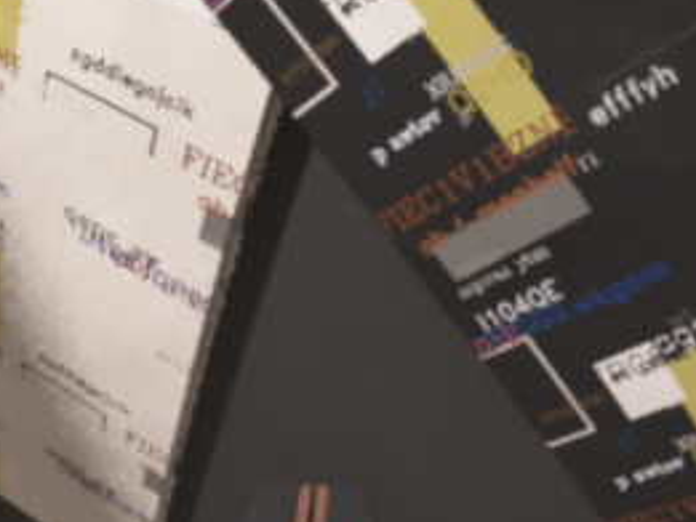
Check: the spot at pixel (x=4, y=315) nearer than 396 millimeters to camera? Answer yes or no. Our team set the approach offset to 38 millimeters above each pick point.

Yes

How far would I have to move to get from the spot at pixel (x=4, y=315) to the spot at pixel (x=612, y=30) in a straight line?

~214 millimeters

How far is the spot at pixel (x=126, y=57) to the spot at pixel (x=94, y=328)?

~91 millimeters

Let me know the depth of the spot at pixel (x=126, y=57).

~199 millimeters

